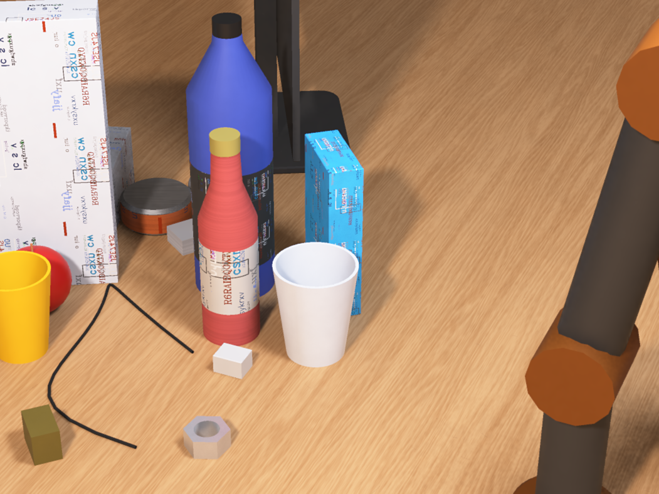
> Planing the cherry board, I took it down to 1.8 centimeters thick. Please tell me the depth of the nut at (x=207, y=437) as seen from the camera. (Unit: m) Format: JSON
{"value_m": 1.381}
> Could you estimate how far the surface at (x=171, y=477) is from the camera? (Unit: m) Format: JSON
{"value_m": 1.332}
